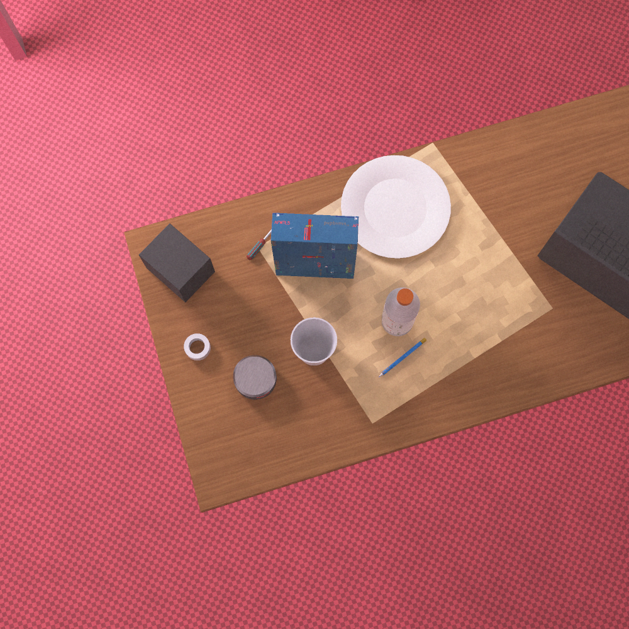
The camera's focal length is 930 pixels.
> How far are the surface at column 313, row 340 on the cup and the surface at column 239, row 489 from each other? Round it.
0.3 metres
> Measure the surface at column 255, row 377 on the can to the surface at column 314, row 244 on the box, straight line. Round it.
0.3 metres
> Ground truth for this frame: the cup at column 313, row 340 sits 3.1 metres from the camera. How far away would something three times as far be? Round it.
9.3 metres
